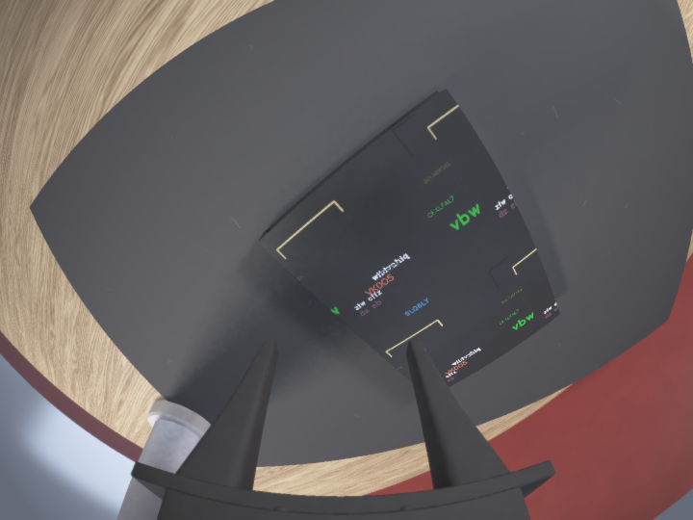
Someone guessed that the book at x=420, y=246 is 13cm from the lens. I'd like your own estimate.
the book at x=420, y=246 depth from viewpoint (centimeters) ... 17
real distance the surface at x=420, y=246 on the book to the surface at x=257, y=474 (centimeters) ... 44.5
